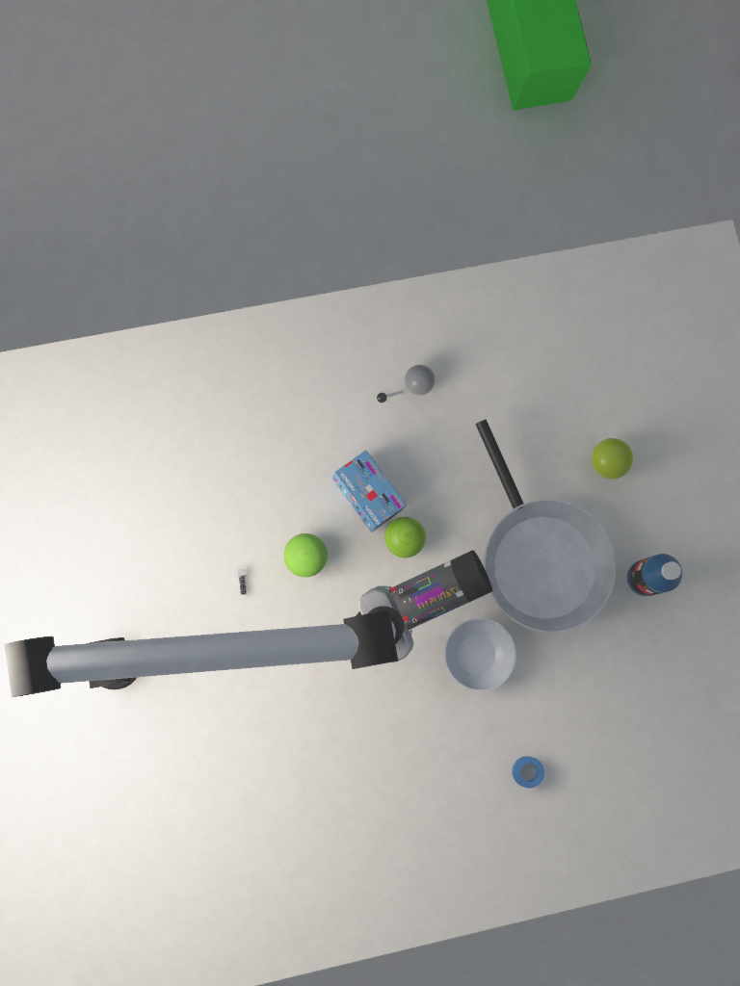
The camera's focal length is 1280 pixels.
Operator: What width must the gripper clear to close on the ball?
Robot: My estimate is 5 cm.
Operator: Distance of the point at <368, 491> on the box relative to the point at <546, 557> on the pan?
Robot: I get 36 cm.
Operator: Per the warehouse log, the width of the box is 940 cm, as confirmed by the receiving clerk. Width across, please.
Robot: It looks closer to 8 cm, so I'd double-check that 940 cm.
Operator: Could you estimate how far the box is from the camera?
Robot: Estimated at 225 cm.
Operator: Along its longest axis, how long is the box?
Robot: Approximately 12 cm.
